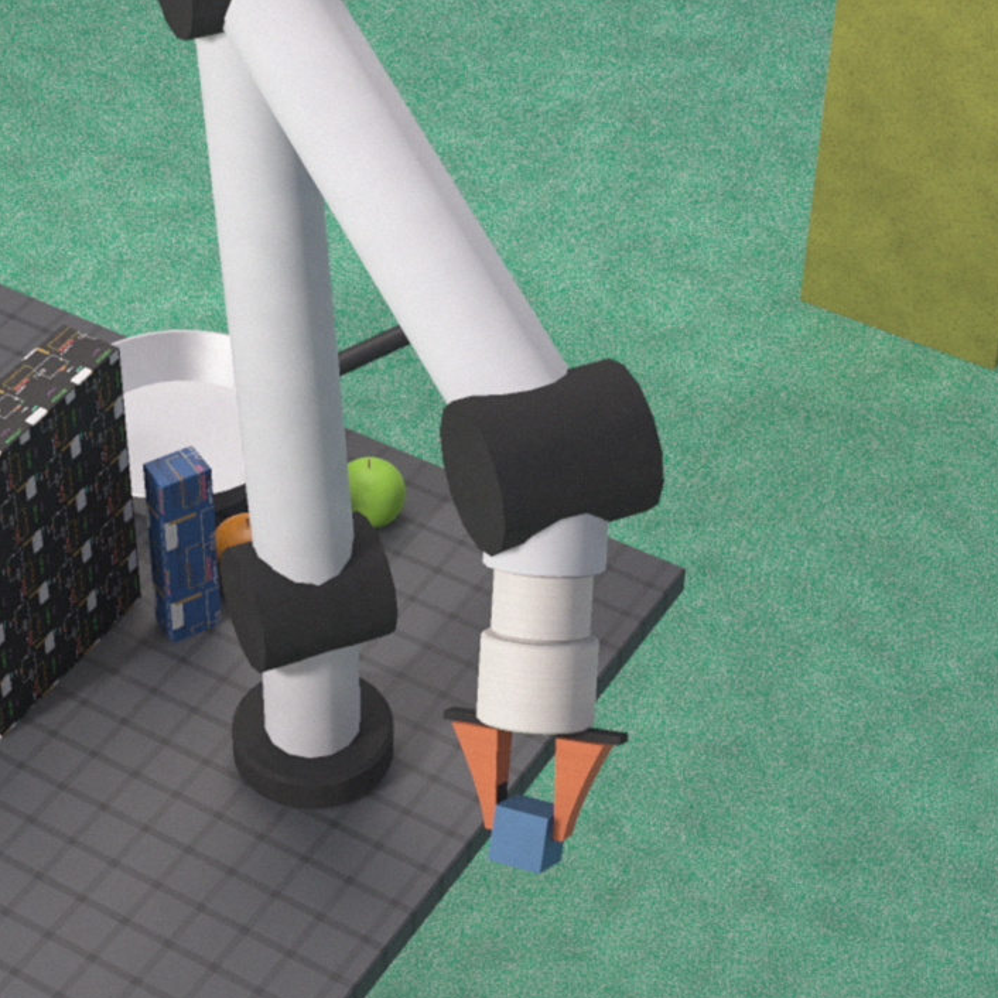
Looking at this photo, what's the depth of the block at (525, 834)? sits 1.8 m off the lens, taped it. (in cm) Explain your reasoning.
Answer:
Distance from the camera = 180.0 cm (from the question)
No estimate is needed, so the answer is 180.0 cm.
